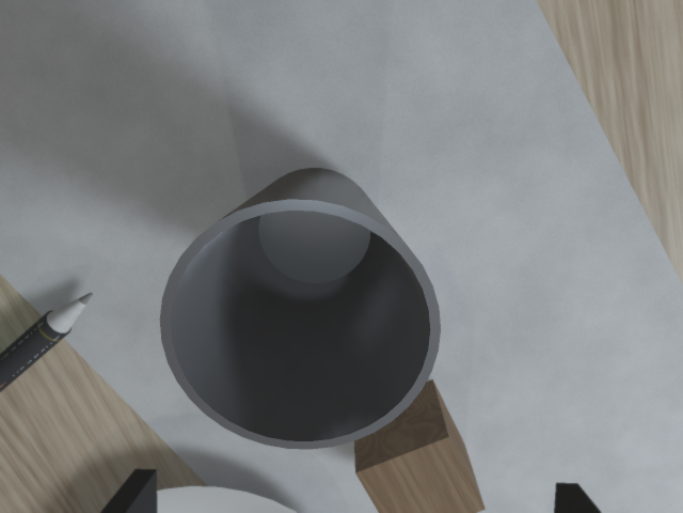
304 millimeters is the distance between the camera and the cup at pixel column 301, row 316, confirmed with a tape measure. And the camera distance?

Based on your figure, 304 millimeters.

